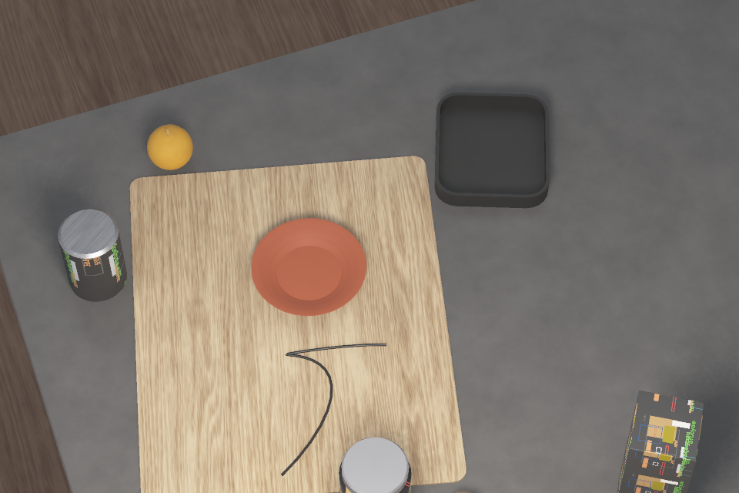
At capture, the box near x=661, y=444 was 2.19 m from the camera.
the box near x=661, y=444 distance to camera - 2.19 m.
